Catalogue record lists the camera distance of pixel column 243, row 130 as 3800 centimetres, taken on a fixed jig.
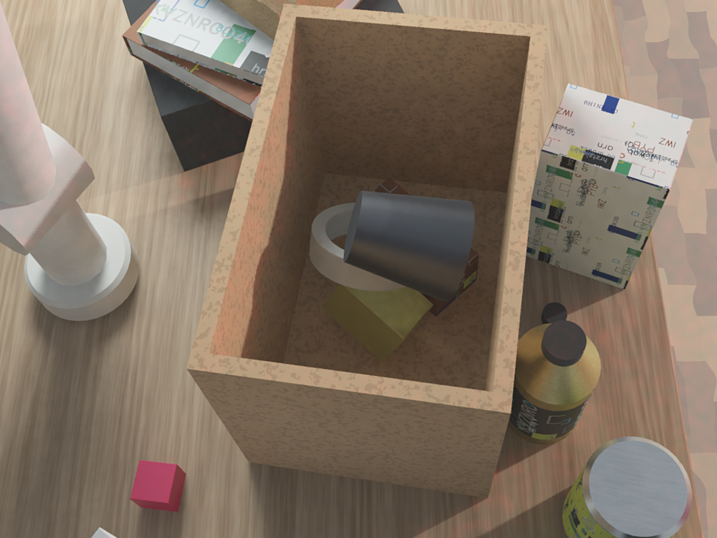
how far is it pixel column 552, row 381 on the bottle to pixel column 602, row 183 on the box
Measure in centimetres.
Approx. 15.7 centimetres.
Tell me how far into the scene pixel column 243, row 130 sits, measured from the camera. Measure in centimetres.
Roughly 87 centimetres. The 3800 centimetres figure must have the wrong number or unit.
